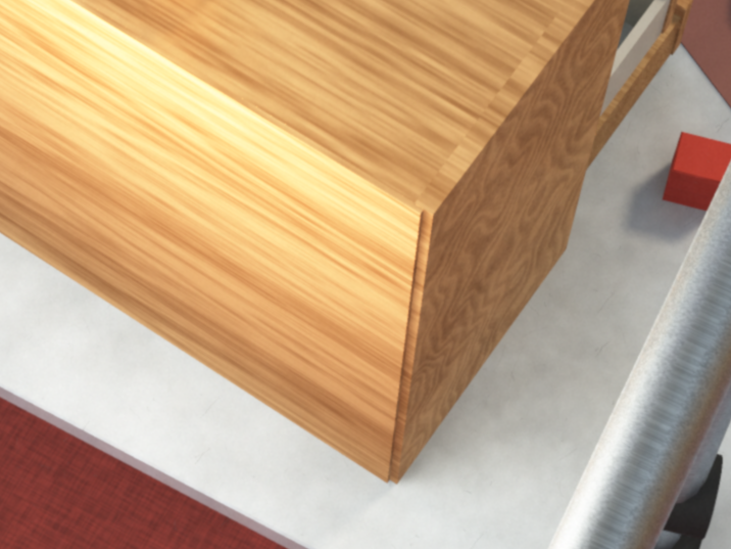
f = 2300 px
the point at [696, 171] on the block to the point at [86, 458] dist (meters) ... 0.96
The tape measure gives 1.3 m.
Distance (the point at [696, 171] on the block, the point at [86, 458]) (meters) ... 1.3
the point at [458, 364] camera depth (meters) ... 2.29
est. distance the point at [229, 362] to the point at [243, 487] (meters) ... 0.13
